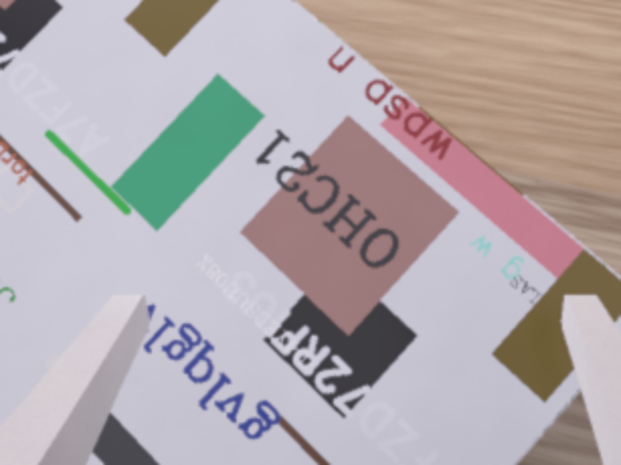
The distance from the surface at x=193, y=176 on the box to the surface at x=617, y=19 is 5.8 inches.
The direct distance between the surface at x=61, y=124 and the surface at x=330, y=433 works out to 4.8 inches.
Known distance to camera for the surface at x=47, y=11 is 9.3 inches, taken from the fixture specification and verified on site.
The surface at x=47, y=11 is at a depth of 9.3 inches.
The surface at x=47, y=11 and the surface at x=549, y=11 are 6.4 inches apart.
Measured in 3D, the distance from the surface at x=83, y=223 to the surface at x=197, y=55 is 2.3 inches.
